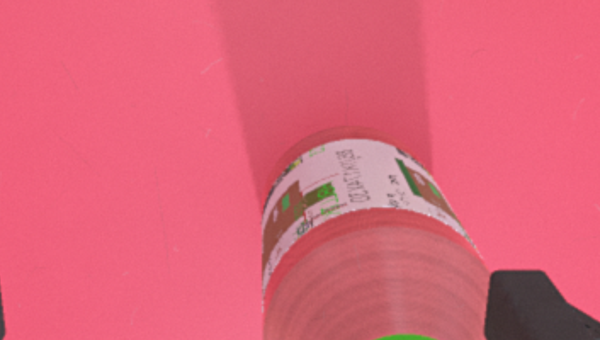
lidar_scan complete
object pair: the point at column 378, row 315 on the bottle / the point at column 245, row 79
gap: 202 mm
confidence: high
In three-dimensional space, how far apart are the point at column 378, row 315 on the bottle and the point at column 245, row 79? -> 202 mm
